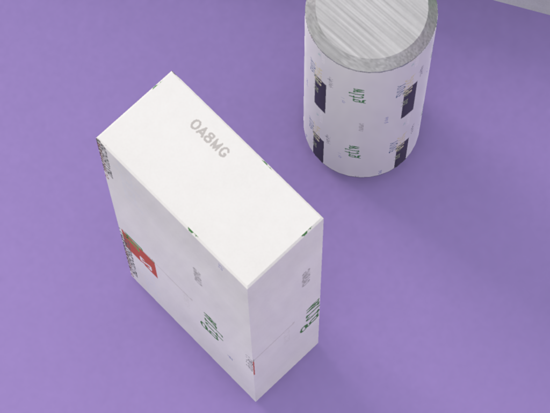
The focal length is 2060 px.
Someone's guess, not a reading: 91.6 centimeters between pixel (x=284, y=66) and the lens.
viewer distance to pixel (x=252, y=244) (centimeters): 74.1
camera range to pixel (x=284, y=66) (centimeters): 95.5
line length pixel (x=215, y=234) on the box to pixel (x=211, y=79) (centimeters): 22.2
